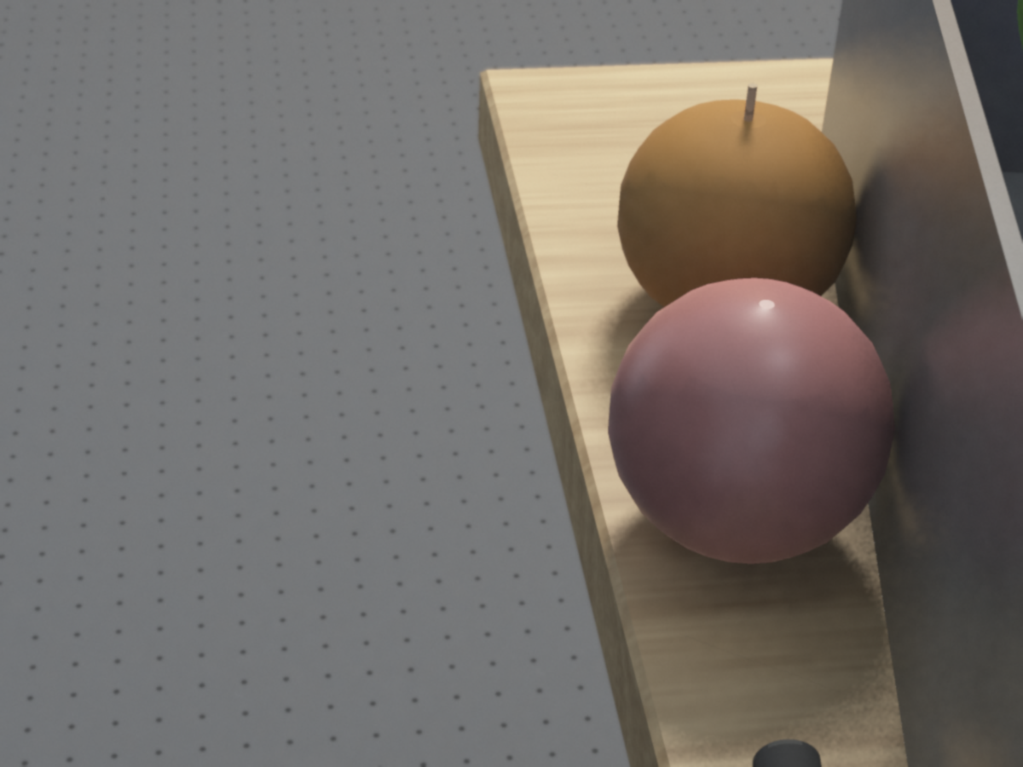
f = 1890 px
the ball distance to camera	41.2 centimeters
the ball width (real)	6.5 centimeters
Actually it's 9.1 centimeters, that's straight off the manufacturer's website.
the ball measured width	9.1 centimeters
